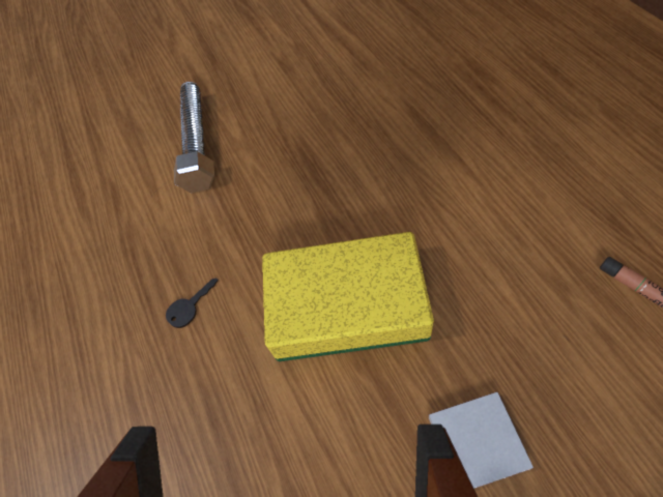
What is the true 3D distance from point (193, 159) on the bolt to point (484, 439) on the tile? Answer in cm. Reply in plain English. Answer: About 30.4 cm apart.
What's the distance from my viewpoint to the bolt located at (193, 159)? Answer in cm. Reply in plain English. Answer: Approximately 40.1 cm.
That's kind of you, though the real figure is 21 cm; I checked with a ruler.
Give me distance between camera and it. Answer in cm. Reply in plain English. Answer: The stated value is 21 cm.
